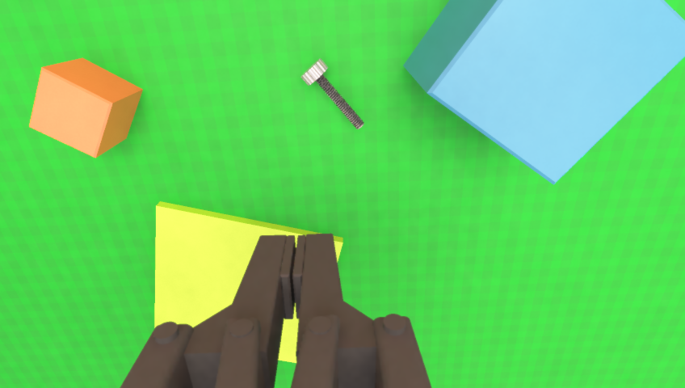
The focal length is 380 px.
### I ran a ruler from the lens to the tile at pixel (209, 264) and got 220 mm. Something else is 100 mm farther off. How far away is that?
320 mm

